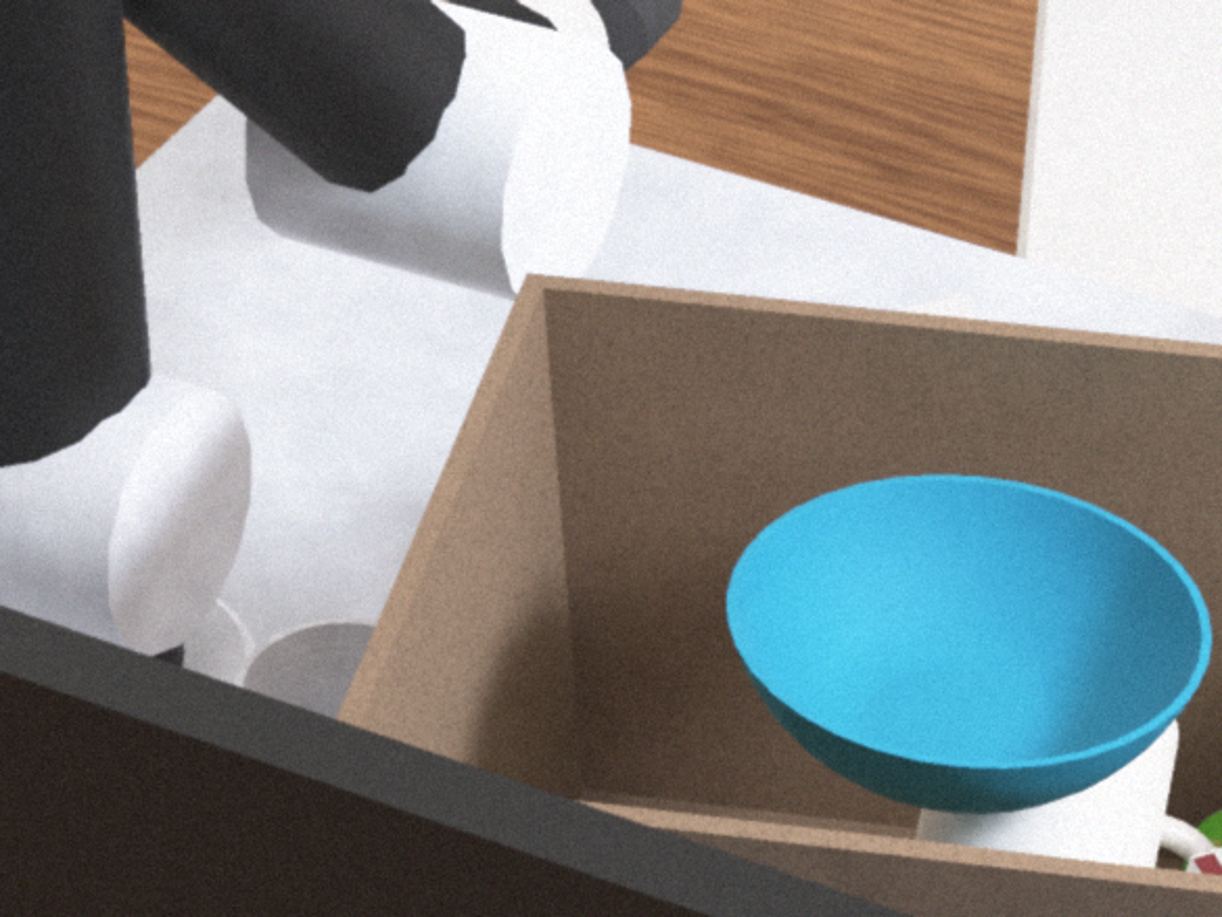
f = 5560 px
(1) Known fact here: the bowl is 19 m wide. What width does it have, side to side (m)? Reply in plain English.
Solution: About 0.15 m, going by the photo. Is 19 m a typo?
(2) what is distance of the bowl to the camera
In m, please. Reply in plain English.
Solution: 1.79 m, roughly.
